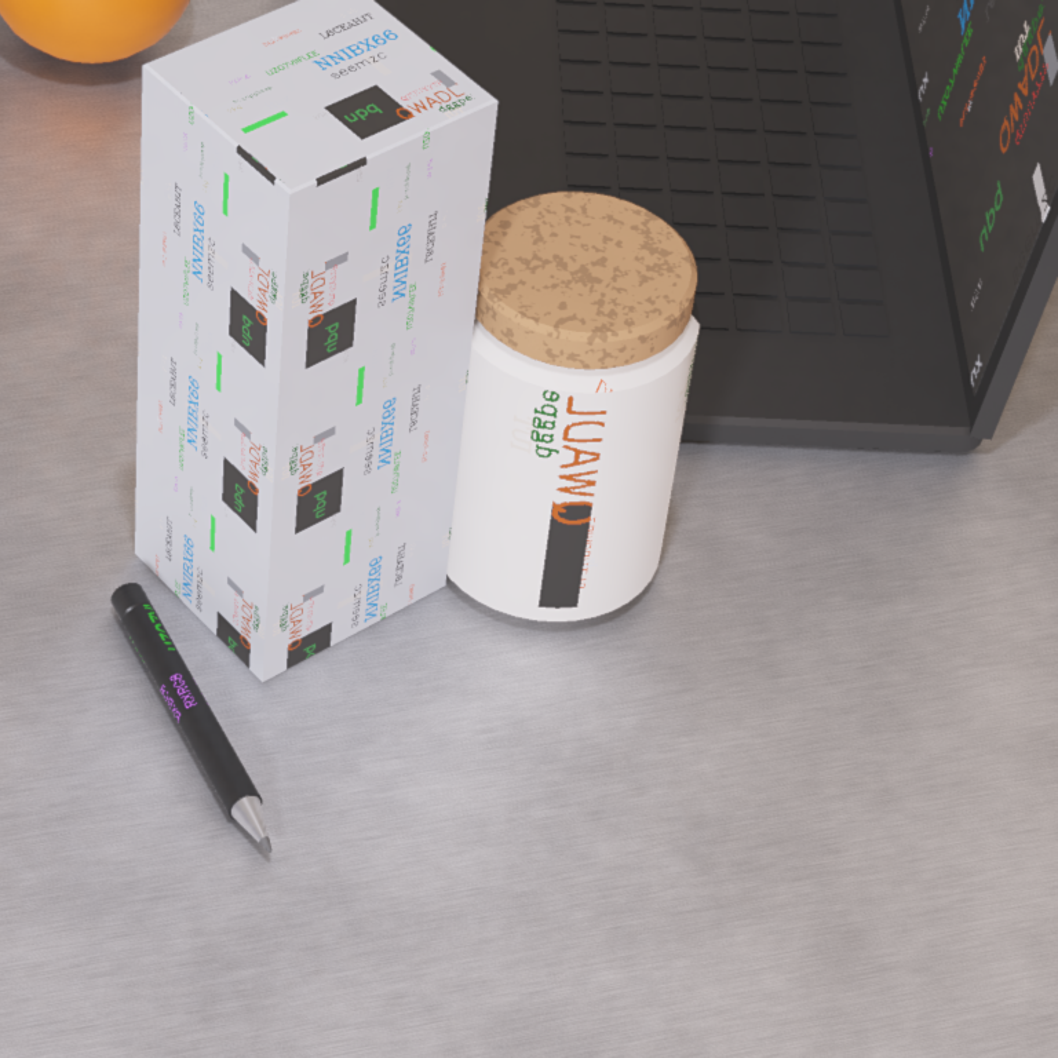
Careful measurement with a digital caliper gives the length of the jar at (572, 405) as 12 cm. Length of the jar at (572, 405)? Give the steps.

Physical size: about 12.0 cm (your figure)
No estimate is needed, so the answer is 12.0 cm.
